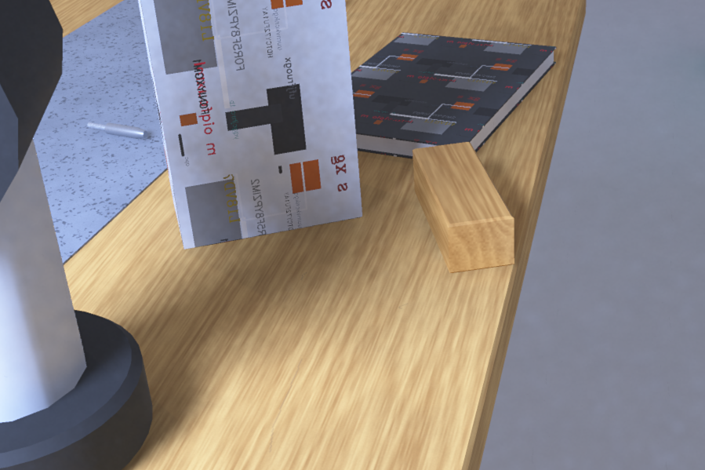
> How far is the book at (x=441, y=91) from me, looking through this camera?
~0.761 meters
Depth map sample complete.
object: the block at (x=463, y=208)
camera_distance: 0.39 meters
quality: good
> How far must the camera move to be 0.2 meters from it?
0.19 meters
